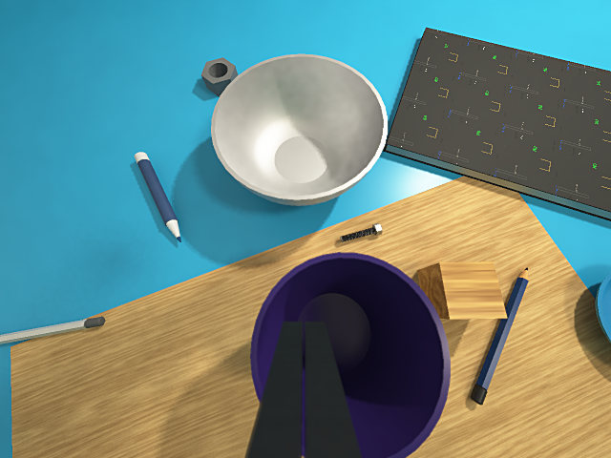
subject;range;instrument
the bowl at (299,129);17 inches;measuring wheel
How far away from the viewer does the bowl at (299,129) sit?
17 inches
